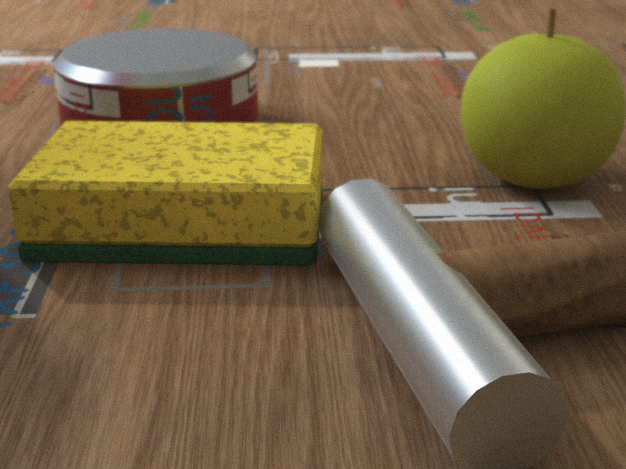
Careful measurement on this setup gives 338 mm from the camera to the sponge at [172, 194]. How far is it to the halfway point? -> It works out to 169 mm.
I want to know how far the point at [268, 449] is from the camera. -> The depth is 251 mm.
